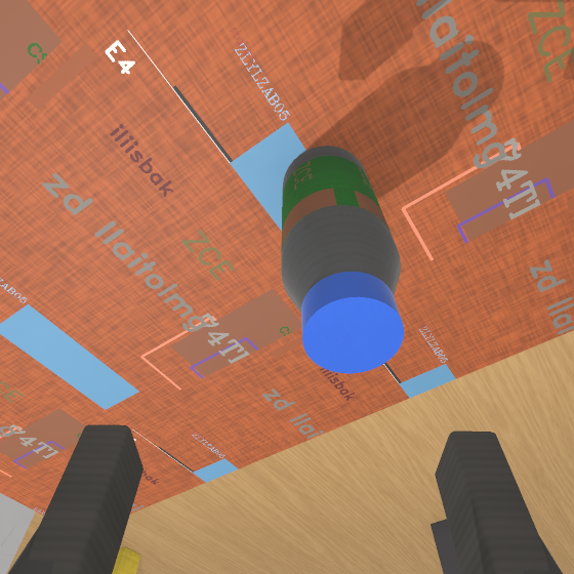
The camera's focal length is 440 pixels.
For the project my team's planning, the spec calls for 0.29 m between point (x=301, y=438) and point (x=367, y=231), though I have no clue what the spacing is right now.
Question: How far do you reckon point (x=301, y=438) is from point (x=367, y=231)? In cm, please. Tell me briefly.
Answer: 23.8 centimetres or so.

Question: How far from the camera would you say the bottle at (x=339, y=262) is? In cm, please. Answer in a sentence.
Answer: It's 13.7 centimetres away.

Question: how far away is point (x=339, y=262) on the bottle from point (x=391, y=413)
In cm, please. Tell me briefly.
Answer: Estimated: 129.3 centimetres.

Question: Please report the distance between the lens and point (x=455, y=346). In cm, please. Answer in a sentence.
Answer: I'd say 28.7 centimetres.

